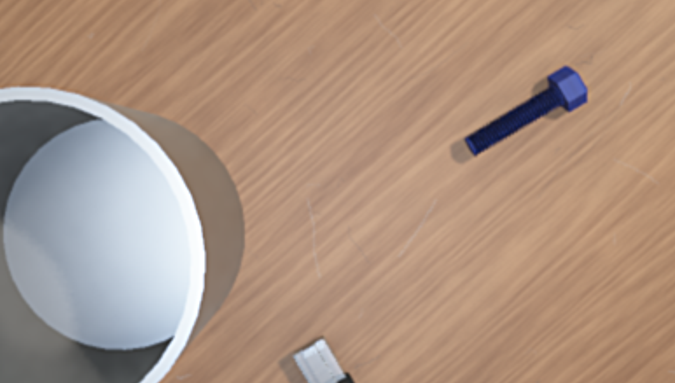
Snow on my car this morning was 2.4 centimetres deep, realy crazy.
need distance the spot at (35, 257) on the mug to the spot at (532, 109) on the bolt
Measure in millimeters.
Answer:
175 mm.
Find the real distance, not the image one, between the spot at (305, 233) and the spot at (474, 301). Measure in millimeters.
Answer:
63 mm.
